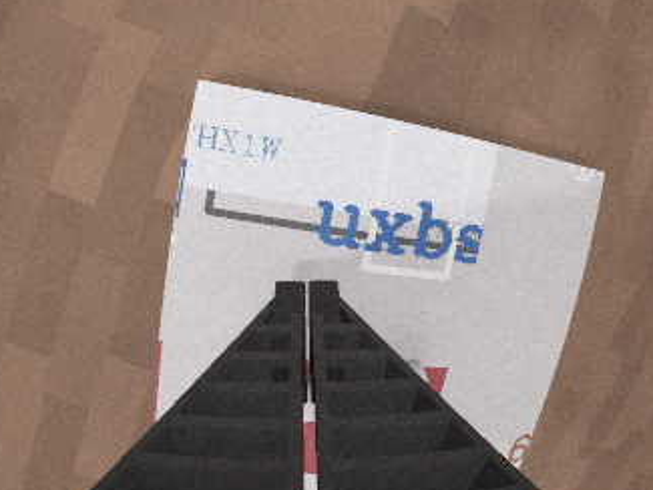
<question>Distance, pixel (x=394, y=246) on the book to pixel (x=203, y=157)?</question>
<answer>approx. 51mm</answer>
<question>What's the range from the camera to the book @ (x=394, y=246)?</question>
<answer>approx. 122mm</answer>
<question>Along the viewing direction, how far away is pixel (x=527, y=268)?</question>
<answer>approx. 133mm</answer>
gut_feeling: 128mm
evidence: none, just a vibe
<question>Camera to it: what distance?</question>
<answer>approx. 133mm</answer>
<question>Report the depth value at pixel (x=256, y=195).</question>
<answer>approx. 112mm</answer>
